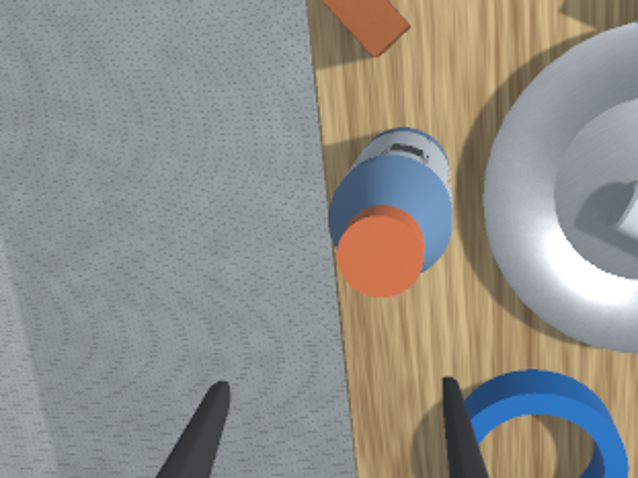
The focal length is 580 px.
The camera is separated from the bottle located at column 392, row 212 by 20.2 centimetres.
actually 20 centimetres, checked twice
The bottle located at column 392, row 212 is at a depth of 20 centimetres.
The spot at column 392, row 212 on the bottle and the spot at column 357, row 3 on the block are 11.8 centimetres apart.
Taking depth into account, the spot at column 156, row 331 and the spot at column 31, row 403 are 38 centimetres apart.
